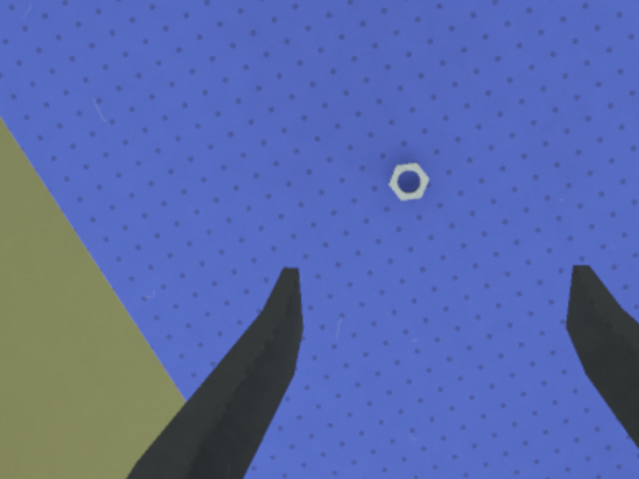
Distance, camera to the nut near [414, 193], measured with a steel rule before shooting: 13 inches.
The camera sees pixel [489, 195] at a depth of 13.2 inches.
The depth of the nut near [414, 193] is 13 inches.
